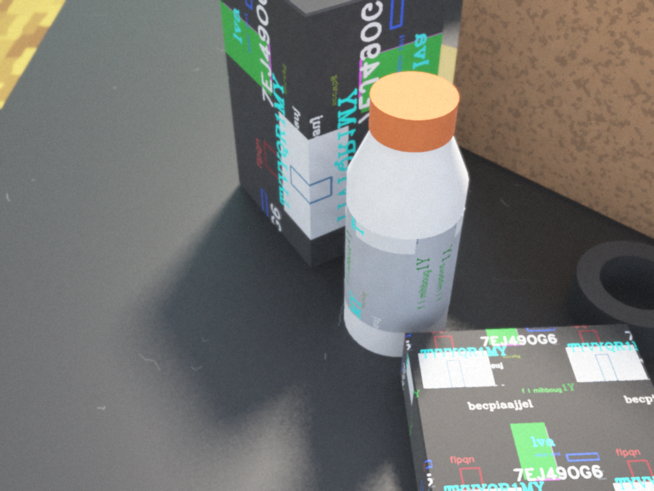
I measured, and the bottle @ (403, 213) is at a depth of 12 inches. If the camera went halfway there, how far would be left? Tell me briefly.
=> That comes to 6 inches.
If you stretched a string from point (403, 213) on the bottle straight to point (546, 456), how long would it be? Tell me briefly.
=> It comes to 4.3 inches.
